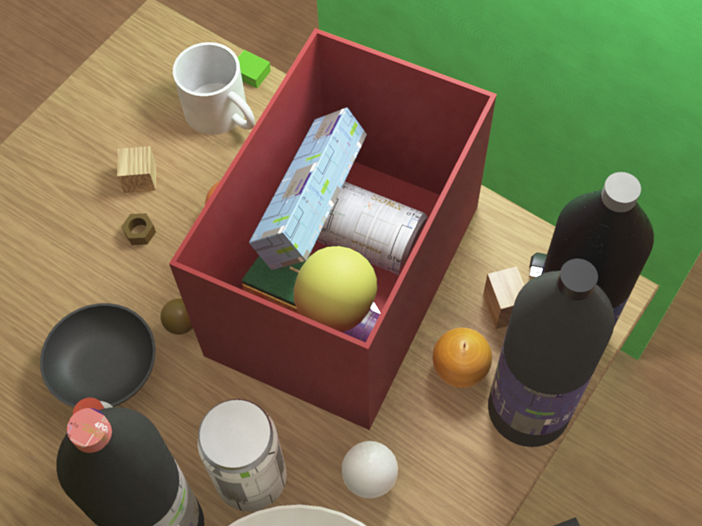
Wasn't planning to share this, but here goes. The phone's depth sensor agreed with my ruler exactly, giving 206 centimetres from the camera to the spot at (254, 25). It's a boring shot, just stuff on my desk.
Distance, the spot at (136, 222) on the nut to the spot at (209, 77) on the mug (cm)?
17.2
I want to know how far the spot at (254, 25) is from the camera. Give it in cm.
206
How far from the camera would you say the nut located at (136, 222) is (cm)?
98.9
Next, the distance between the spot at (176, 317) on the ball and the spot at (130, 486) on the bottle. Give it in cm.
25.8
